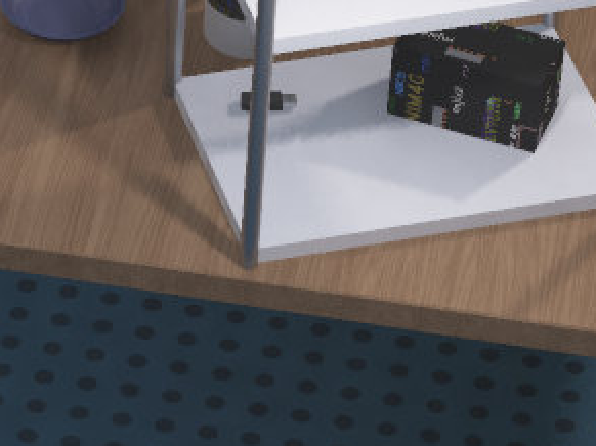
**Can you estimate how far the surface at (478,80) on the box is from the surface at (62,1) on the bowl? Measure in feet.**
Straight line: 1.3 feet.

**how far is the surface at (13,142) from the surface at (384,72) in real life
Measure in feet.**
About 1 foot.

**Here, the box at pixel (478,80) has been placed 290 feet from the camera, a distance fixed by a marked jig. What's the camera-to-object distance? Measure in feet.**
It looks closer to 13 feet, so I'd double-check that 290 feet.

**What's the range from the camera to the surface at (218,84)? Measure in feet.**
Its depth is about 13.2 feet.

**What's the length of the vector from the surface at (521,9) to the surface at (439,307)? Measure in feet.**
The distance is about 0.8 feet.

